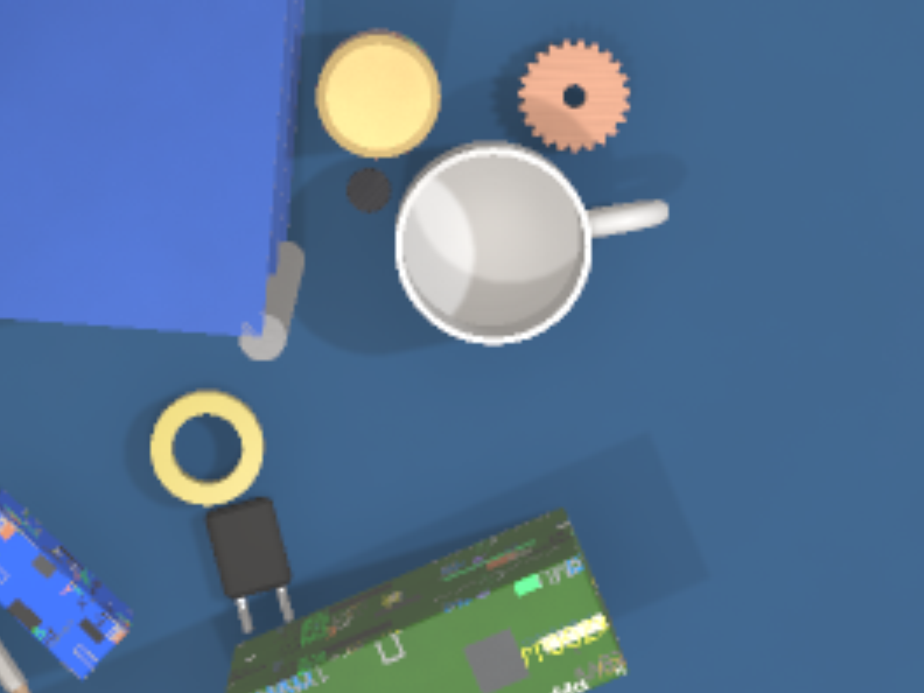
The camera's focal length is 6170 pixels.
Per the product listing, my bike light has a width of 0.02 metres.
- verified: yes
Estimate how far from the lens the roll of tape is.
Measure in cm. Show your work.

Real size ≈ 4.9 cm
Opposite edges: (152, 446), (260, 446)
Size in pixels = 260 − 152 = 108 px
Distance from the camera = focal length × real size ÷ size in pixels = 6170 × 4.9 ÷ 108 = 279.9 cm
